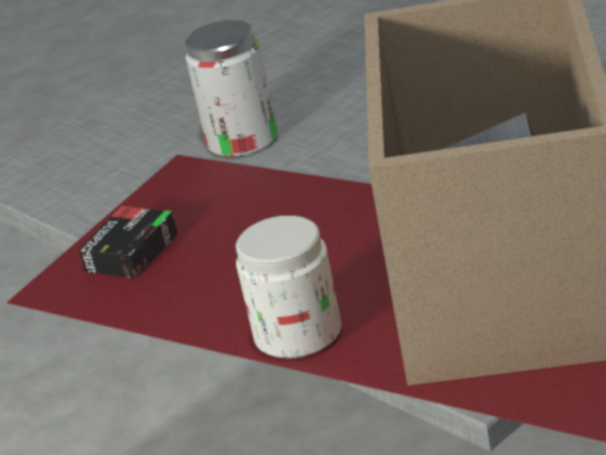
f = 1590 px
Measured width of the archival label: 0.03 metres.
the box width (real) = 0.09 metres.
